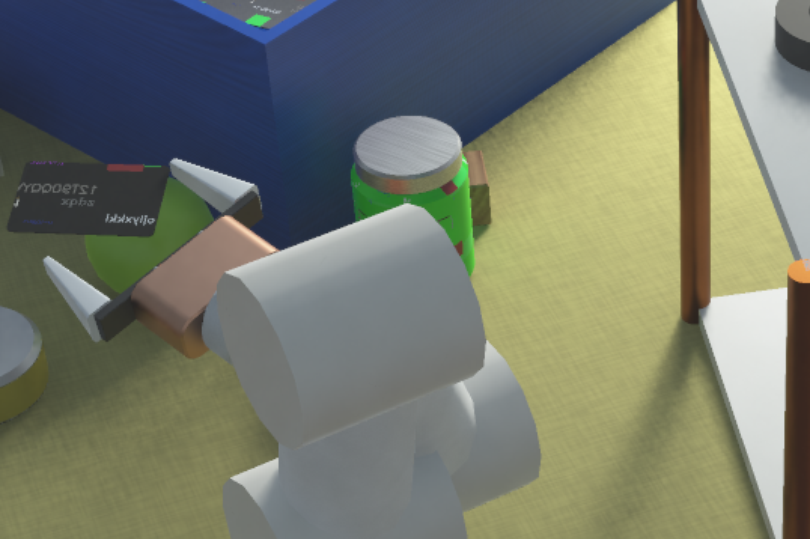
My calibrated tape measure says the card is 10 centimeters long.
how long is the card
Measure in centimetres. It's 10 centimeters.
